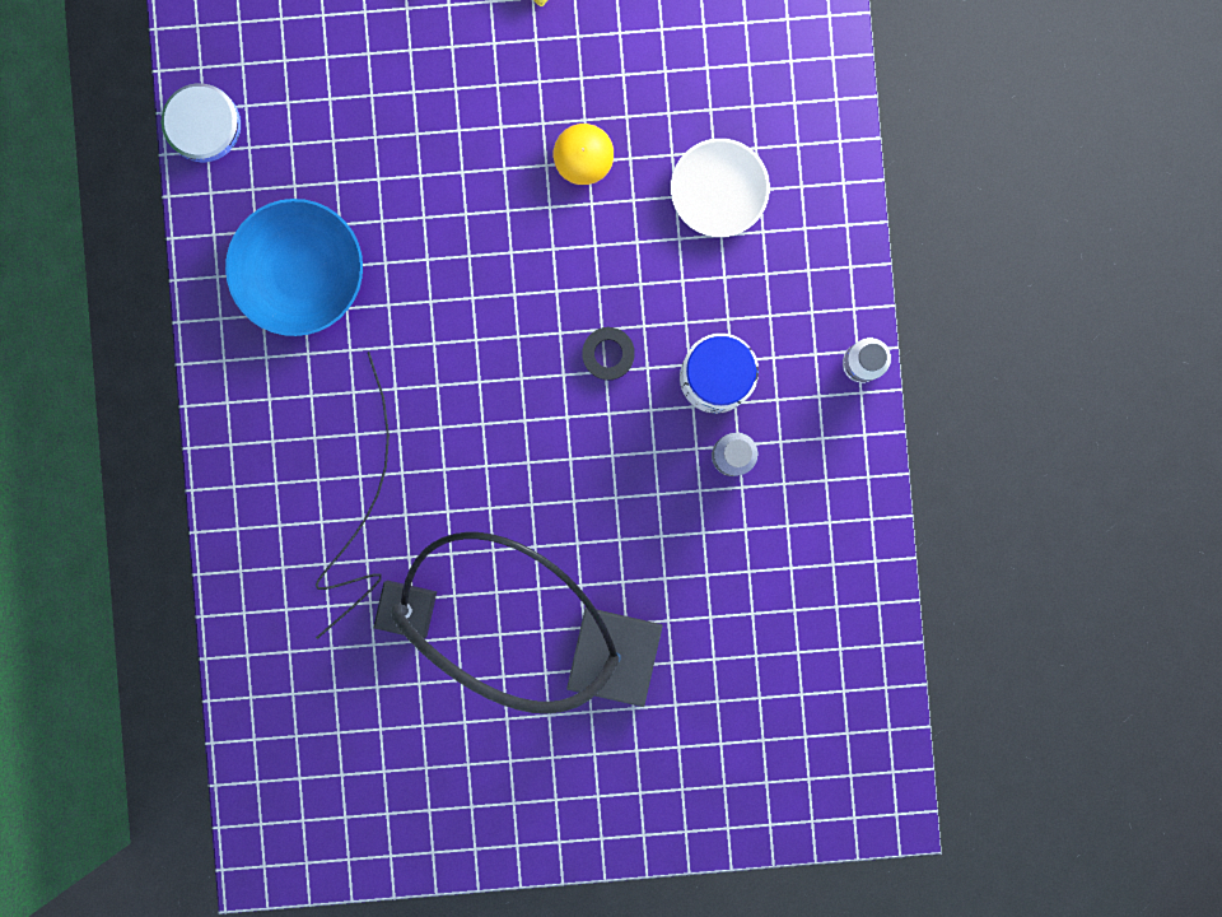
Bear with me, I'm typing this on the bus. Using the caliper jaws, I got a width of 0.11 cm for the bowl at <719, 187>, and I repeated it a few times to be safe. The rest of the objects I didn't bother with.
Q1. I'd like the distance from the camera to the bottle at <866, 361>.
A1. 2.51 metres

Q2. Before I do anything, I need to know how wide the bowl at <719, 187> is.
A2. 0.11 cm can't be right. It looks like about 0.11 metres.

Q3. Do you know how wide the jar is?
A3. 0.09 metres

